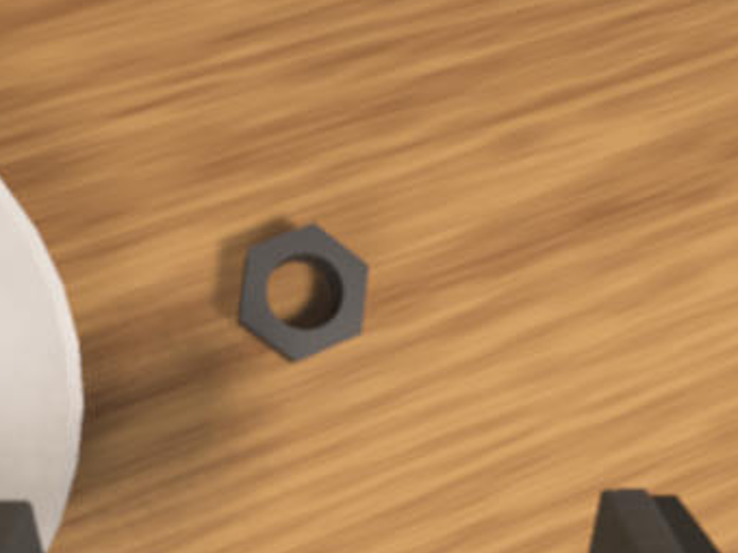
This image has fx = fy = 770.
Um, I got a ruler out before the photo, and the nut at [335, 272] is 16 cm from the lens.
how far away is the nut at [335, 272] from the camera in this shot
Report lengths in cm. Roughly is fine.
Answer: 16 cm.
